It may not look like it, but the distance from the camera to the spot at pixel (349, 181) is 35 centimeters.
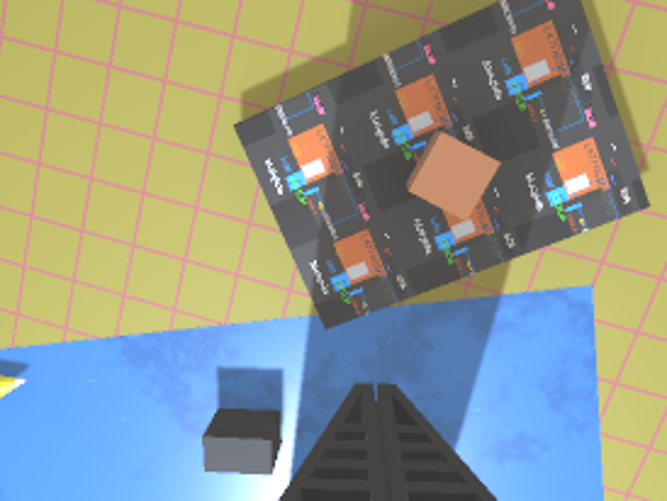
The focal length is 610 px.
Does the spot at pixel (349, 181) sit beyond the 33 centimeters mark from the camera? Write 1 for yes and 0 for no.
1
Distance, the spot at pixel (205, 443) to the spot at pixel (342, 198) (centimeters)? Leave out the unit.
17
